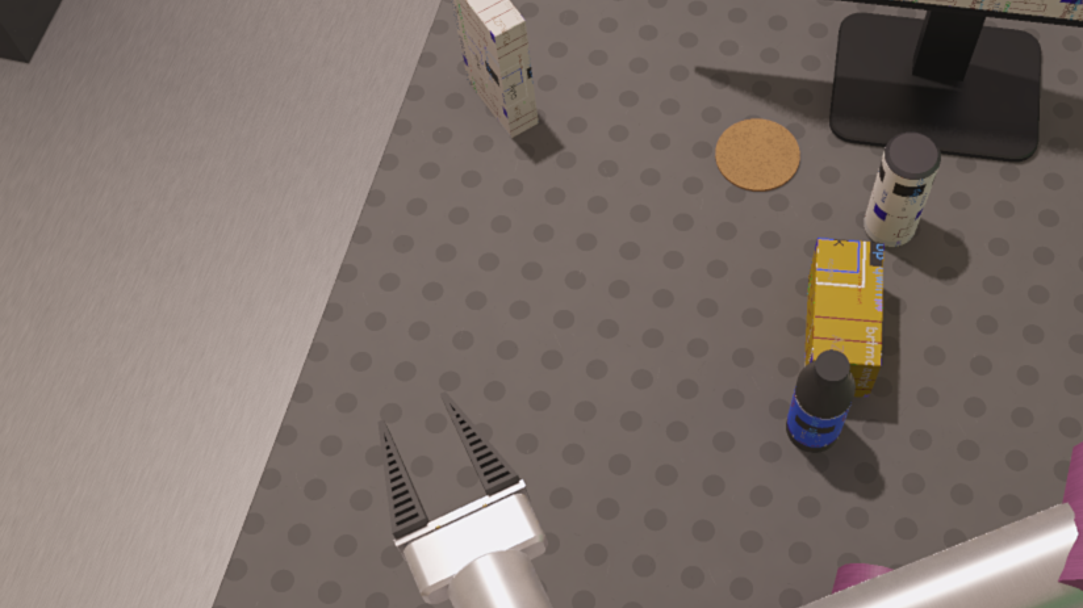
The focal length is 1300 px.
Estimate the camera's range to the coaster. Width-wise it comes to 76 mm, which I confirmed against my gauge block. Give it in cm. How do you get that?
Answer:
Actual span = 7.6 cm, as given
Endpoints: (715, 154), (799, 154)
Apparent span = 799 - 715 = 84 px
Distance = focal length * actual span / apparent span = 1300 * 7.6 / 84 = 117.6 cm
